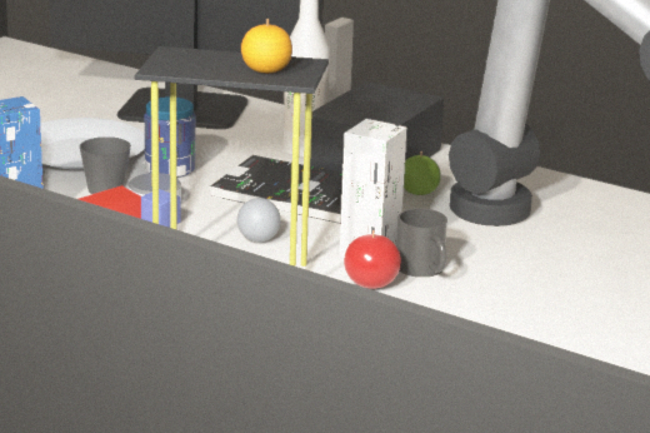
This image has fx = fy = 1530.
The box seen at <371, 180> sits 2.21 m from the camera.
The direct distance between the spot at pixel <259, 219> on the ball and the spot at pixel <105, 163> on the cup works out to 0.3 m.
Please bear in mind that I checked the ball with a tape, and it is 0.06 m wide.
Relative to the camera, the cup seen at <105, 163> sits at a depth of 2.24 m.
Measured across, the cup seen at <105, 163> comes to 0.06 m.
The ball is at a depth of 2.09 m.
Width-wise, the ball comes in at 0.06 m.
